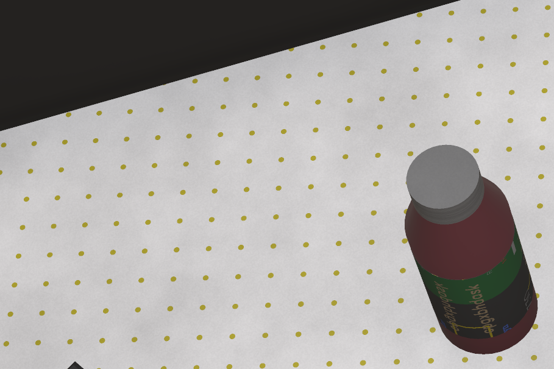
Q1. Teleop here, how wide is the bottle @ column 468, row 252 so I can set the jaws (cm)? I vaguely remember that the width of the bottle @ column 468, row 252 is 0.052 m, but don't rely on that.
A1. ~4.4 cm

